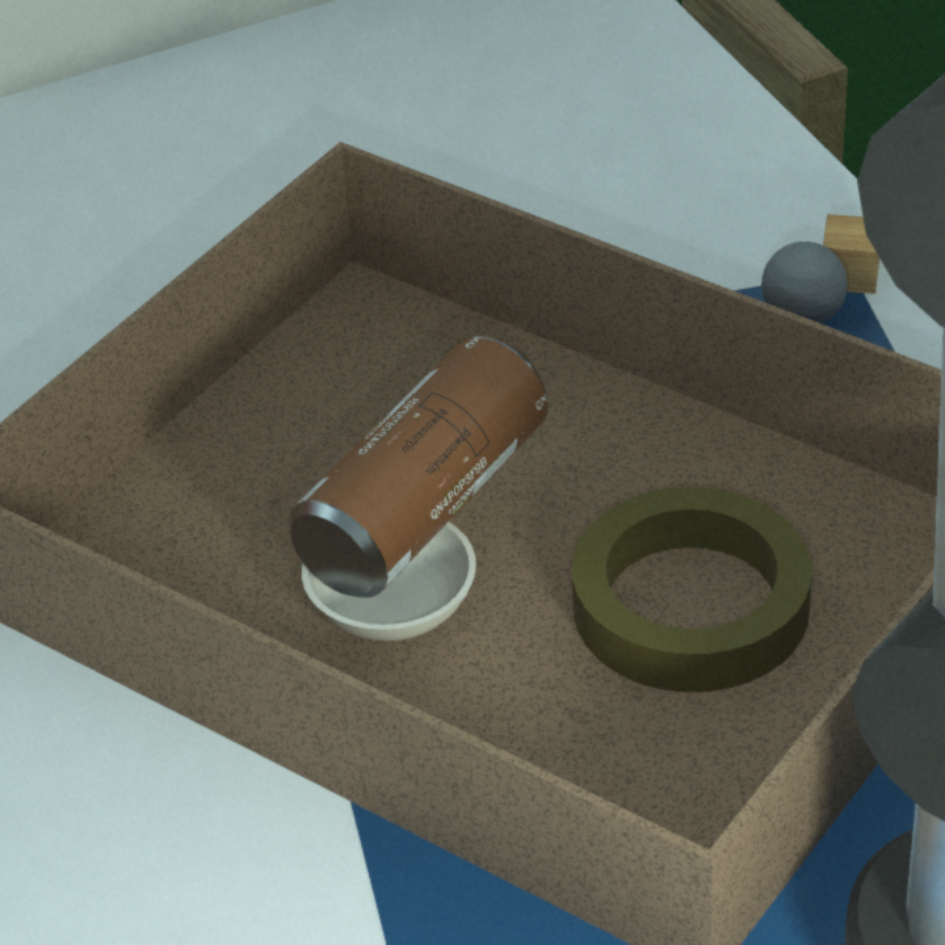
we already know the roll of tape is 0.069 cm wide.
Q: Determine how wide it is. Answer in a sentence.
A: 0.069 cm can't be right. It looks like about 10.4 cm.
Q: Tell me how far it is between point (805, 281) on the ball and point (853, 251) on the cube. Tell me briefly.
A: Straight line: 4.5 cm.
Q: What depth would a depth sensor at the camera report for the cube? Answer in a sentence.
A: The depth is 138 cm.
